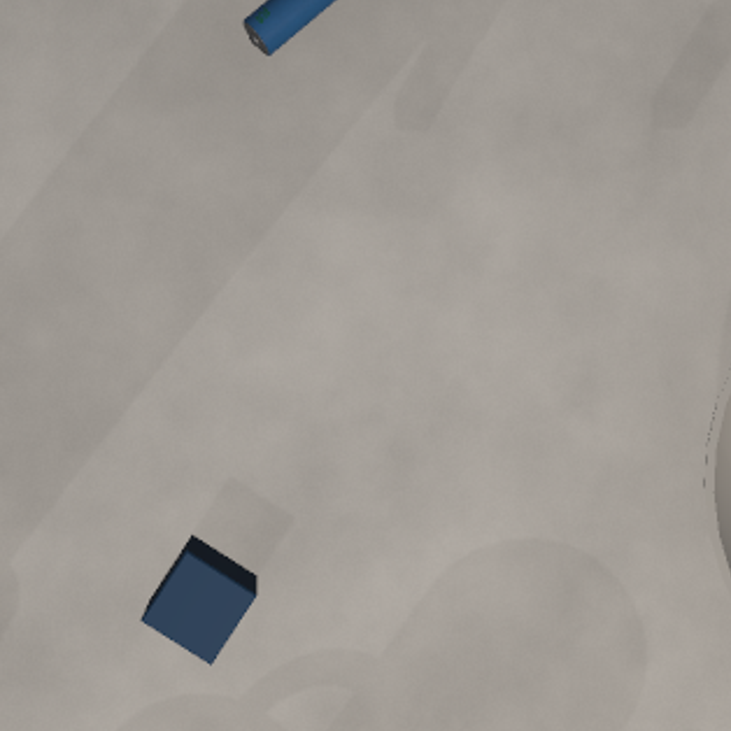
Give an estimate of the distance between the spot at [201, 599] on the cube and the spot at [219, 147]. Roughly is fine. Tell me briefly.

Roughly 0.15 metres in a straight line.

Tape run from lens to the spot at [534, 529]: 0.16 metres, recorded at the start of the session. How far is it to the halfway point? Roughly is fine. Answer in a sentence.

It works out to 0.08 metres.

